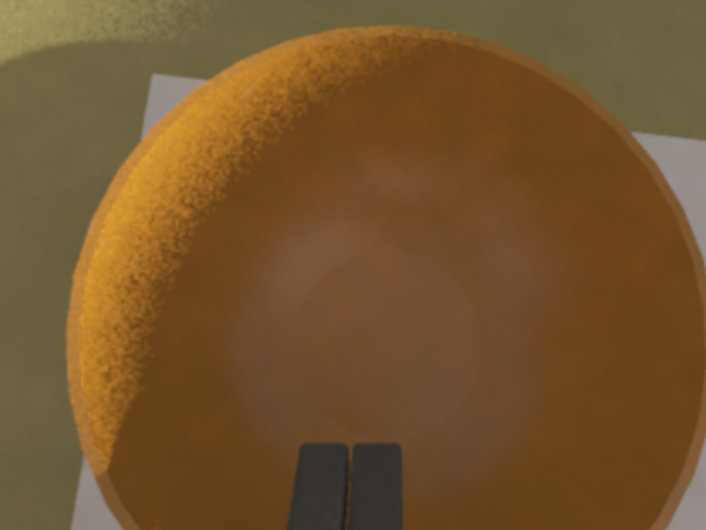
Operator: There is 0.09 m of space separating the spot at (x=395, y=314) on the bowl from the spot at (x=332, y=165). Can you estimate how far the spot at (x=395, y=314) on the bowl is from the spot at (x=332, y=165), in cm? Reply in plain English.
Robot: Going straight from the spot at (x=395, y=314) on the bowl to the spot at (x=332, y=165) covers 9 centimetres.
